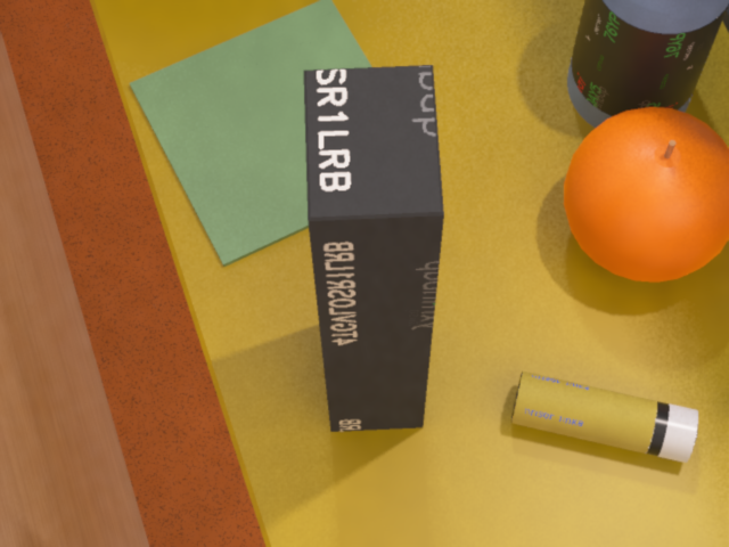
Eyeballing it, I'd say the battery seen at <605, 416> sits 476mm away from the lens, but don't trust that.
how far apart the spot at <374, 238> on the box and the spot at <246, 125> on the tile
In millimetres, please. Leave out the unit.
232

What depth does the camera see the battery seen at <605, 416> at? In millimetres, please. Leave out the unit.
528

